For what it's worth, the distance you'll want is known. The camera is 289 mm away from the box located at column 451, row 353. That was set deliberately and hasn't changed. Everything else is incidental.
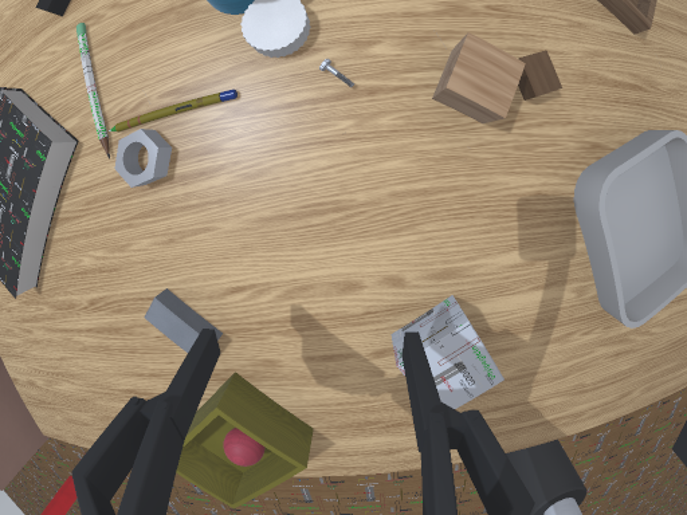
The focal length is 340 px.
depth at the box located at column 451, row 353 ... 289 mm
